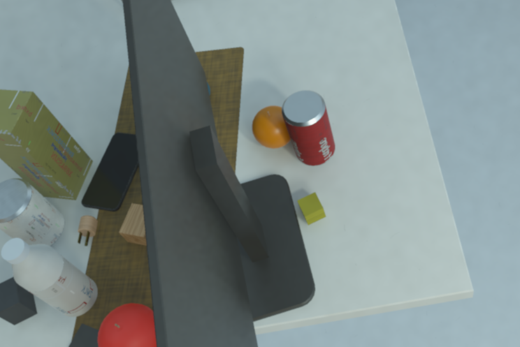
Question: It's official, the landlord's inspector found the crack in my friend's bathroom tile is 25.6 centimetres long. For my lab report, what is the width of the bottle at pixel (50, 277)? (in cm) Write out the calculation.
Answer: Depth ≈ 83.8 cm
Endpoints: (35, 294), (61, 255)
Span in pixels = √((61 - 35)² + (294 - 255)²) = 47 px
Focal length ≈ 630 px
Physical span = depth · span in pixels / focal length = 83.8 · 47 / 630 = 6.3 cm
